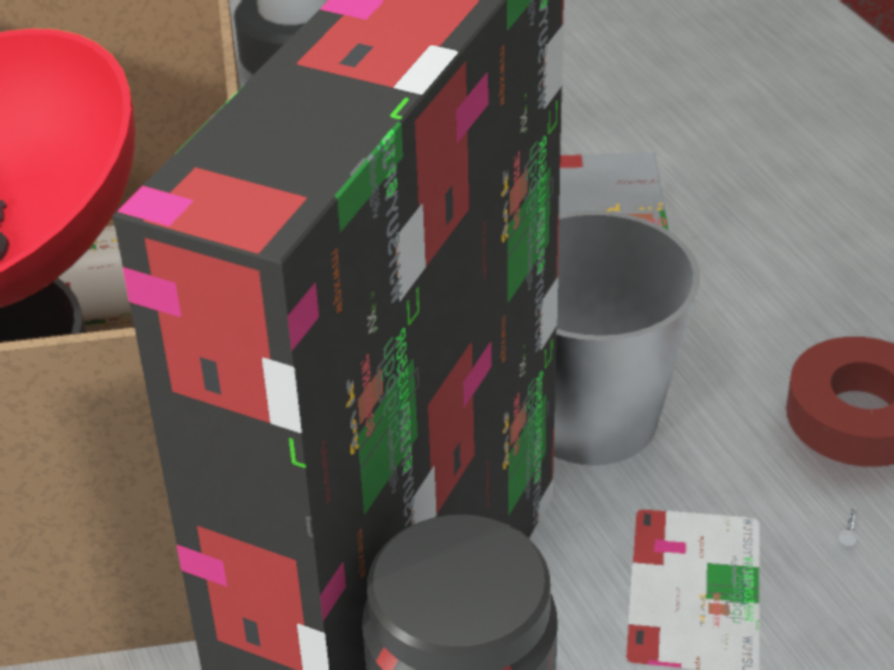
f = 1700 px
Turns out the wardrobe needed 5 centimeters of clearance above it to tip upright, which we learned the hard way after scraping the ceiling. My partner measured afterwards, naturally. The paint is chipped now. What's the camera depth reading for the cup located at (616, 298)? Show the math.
Physical size ≈ 11.1 cm
Opposite edges: (624, 457), (630, 215)
Apparent size = √((630 - 624)² + (457 - 215)²) = 242 px
Distance = focal length × physical size / apparent size = 1700 × 11.1 / 242 = 78.0 cm
